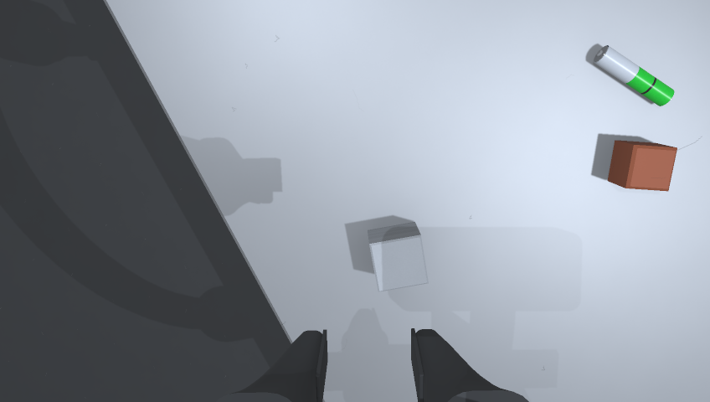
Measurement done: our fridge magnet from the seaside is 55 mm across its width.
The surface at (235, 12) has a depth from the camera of 279 mm.
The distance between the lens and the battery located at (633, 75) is 279 mm.
